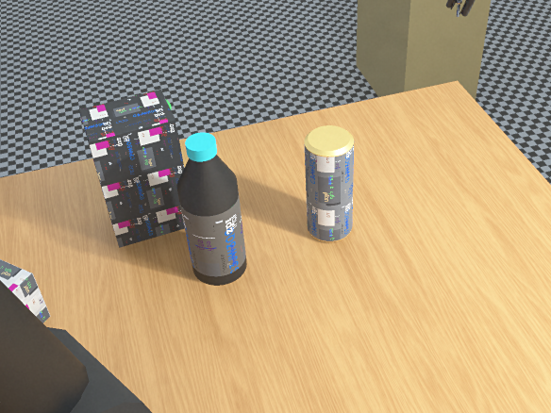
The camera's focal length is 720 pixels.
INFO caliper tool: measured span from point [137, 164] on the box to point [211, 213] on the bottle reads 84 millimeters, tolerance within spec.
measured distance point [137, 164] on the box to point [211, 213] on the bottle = 84 millimeters
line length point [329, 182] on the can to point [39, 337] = 278 millimeters
